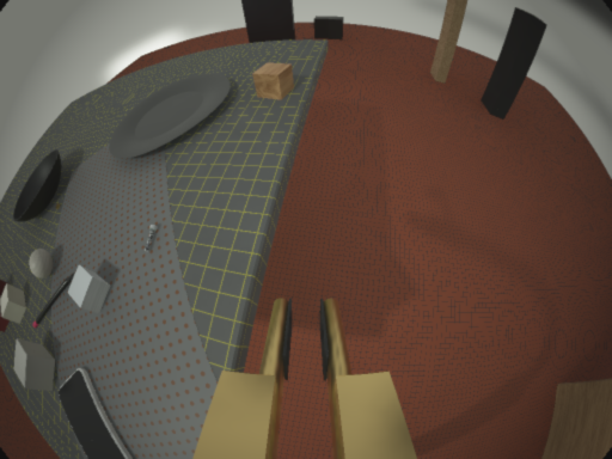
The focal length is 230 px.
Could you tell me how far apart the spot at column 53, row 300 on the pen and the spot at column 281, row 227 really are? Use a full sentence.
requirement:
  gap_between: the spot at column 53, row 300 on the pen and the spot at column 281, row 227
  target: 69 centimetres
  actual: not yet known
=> The straight-line distance between the spot at column 53, row 300 on the pen and the spot at column 281, row 227 is 90.4 centimetres.
